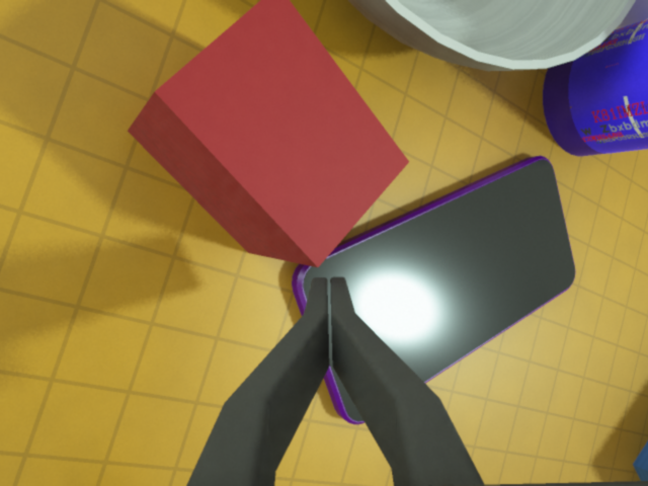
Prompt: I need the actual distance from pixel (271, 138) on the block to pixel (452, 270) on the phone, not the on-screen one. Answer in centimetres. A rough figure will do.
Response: About 13cm apart.

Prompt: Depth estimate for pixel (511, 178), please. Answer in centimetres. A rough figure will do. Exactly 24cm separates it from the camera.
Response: 24cm.

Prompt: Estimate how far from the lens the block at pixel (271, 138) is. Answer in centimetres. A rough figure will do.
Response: The depth is 13cm.

